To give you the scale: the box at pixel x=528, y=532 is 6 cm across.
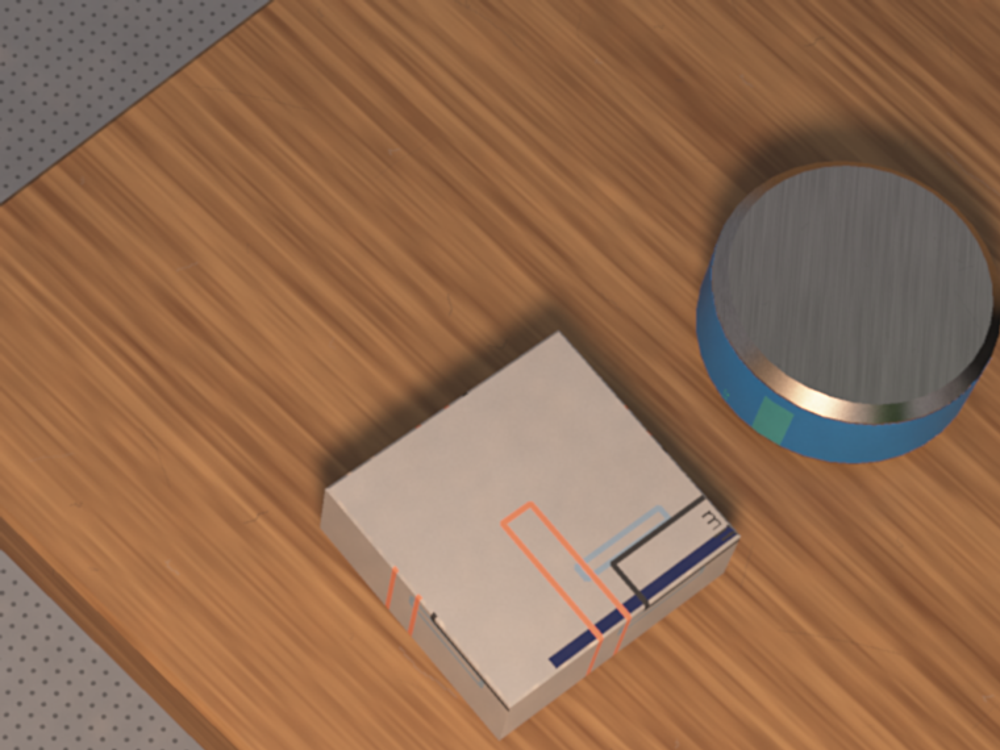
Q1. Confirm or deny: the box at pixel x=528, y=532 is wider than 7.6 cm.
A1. No

